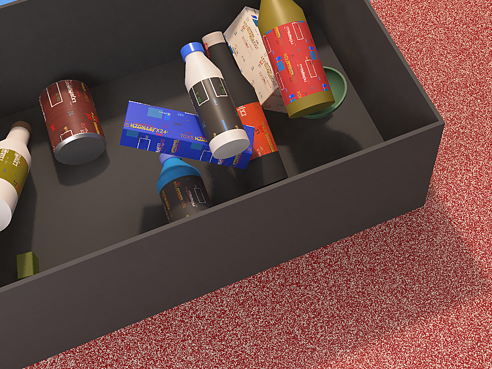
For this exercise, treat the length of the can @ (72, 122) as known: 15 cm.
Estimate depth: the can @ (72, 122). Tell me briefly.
The camera is 125.2 cm from the can @ (72, 122).

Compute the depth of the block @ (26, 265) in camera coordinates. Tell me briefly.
Depth: 117.3 cm.

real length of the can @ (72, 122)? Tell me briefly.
15 cm end to end.

